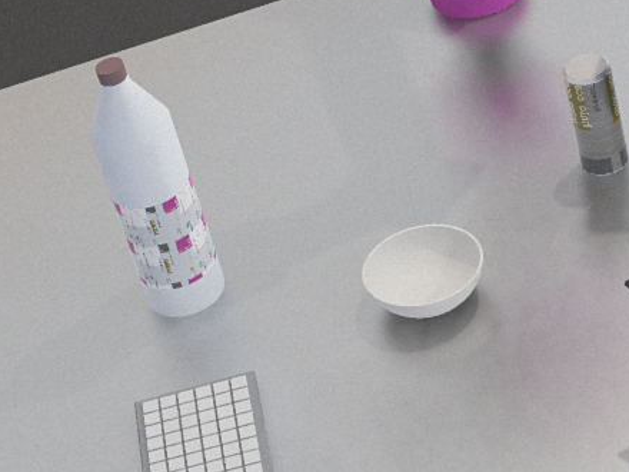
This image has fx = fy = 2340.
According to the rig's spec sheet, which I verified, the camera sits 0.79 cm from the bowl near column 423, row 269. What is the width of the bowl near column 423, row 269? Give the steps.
0.79 cm can't be right, so I'll go by the picture.
Depth ≈ 247.6 cm
Edges: (362, 271), (481, 271)
Apparent size = 481 − 362 = 119 px
True size = depth × apparent size ÷ focal length = 247.6 × 119 ÷ 2340 = 12.6 cm
